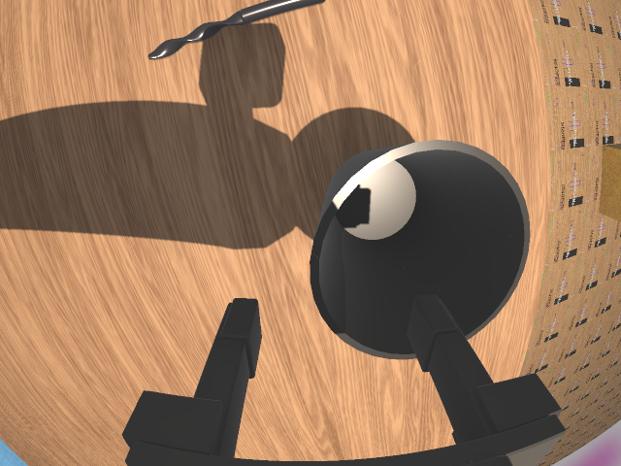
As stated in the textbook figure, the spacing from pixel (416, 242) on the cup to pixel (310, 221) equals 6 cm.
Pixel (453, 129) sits 15.8 cm from the camera.
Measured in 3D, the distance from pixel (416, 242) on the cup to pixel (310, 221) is 6 cm.
